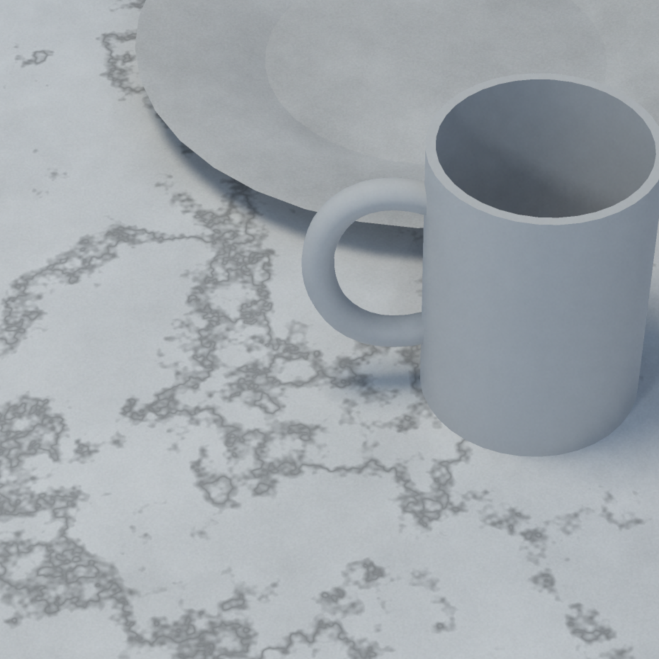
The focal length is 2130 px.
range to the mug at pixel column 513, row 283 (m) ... 0.605
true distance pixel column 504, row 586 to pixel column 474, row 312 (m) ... 0.08
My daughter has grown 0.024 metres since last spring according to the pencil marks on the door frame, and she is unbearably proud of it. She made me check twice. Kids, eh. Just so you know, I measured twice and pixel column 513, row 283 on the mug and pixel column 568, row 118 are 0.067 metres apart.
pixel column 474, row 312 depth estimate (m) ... 0.621
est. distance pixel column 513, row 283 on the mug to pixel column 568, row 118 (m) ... 0.067
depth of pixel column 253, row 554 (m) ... 0.627
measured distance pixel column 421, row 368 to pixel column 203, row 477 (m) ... 0.079
